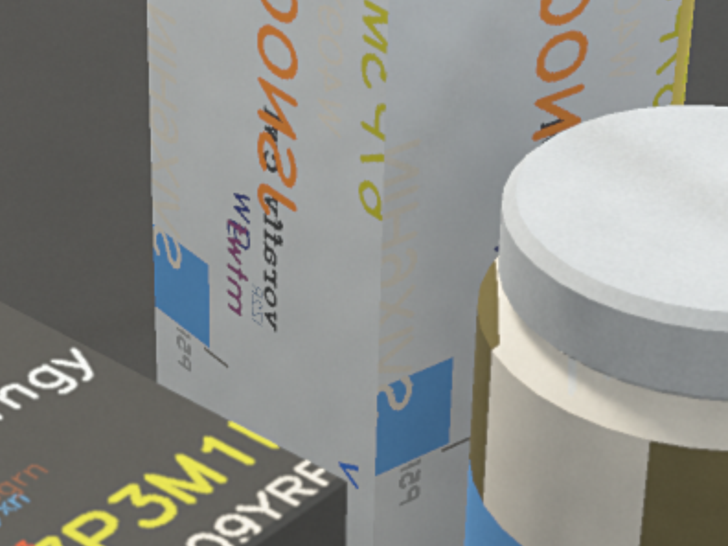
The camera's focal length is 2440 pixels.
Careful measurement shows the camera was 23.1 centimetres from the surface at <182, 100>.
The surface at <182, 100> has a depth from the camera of 23.1 centimetres.
